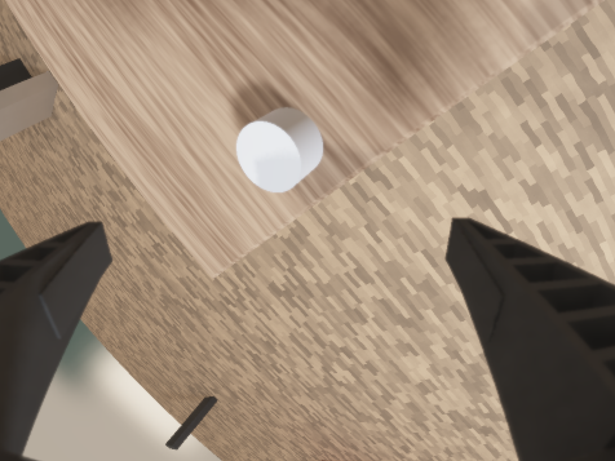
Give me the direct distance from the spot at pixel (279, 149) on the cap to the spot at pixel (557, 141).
1022mm
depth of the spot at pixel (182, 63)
171mm
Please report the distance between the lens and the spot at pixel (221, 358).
2474mm
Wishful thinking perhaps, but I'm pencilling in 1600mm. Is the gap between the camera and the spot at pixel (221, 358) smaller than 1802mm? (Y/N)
N
